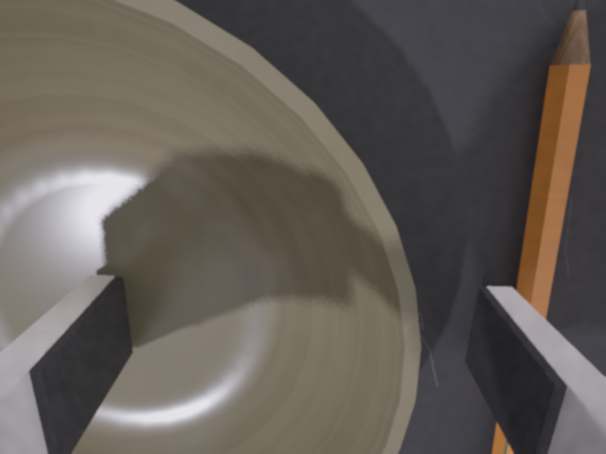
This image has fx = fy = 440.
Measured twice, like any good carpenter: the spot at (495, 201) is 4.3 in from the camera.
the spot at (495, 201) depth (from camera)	4.3 in
